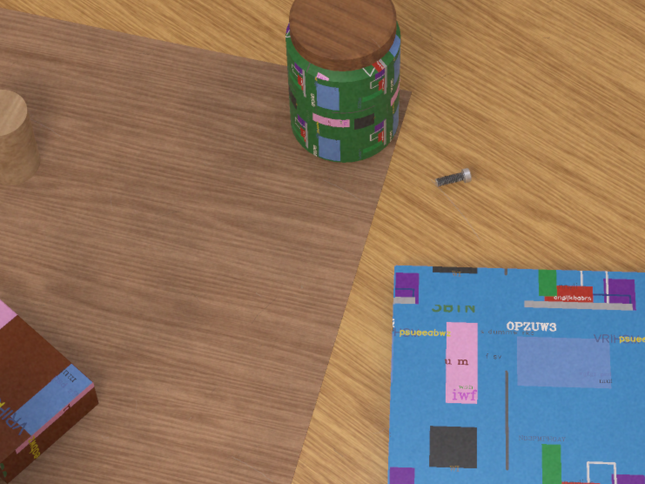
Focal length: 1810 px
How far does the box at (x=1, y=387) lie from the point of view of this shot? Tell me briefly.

Around 1056 mm.

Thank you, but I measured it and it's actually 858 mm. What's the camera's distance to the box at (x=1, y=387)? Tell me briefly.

858 mm.

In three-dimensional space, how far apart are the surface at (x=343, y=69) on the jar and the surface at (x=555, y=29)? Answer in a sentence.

I get 169 mm.

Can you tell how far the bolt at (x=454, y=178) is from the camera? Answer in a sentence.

The depth is 941 mm.

